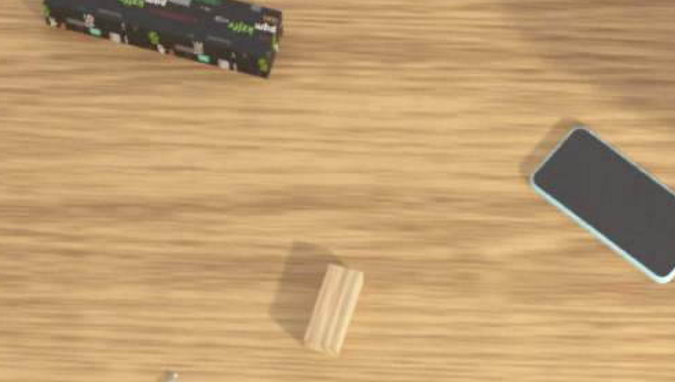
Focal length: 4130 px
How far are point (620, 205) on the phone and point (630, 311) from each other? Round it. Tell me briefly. approx 0.1 m
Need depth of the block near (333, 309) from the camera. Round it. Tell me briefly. About 3.3 m.
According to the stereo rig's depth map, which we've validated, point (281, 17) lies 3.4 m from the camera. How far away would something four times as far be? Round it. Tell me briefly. Going by the figure you gave, it's 13.6 m.
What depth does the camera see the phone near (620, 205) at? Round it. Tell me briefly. 3.3 m from the camera.
